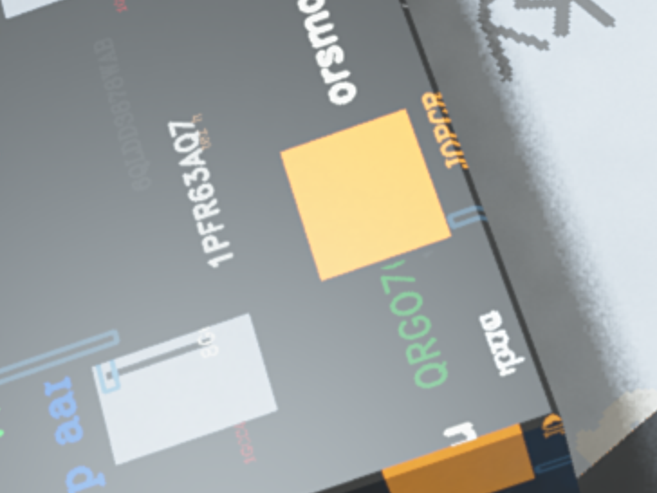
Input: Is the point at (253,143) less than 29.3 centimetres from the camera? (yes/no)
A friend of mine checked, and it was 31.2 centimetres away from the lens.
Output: no
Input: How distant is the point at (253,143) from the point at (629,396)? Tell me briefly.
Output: I get 11.3 centimetres.
